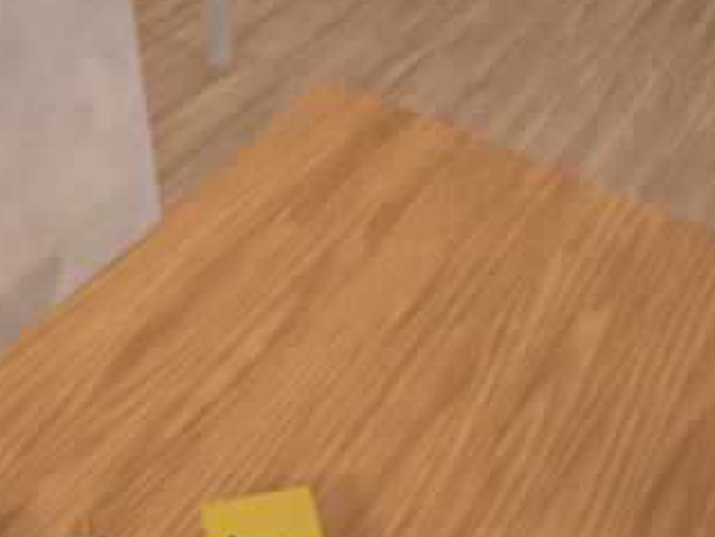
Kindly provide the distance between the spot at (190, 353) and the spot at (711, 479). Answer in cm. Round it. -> 32 centimeters
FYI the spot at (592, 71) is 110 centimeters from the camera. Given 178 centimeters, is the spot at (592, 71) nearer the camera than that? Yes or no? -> Yes
